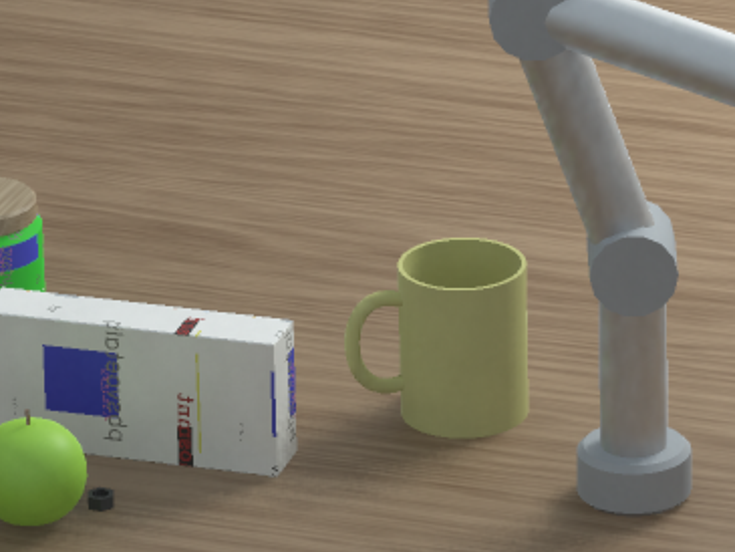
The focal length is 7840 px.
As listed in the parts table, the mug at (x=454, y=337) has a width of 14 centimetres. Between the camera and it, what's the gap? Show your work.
Physical size ≈ 14.0 cm (as stated)
Opposite edges: (345, 338), (526, 338)
Size in pixels = 526 − 345 = 181 px
Distance = focal length × physical size / size in pixels = 7840 × 14.0 / 181 = 606.4 cm
